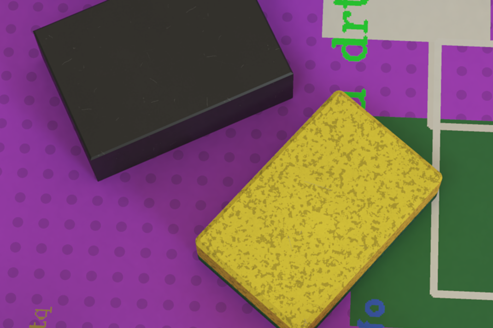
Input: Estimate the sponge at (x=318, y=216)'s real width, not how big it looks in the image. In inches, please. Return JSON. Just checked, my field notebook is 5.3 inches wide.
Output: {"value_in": 2.3}
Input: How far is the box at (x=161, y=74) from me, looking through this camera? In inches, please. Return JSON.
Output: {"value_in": 26.5}
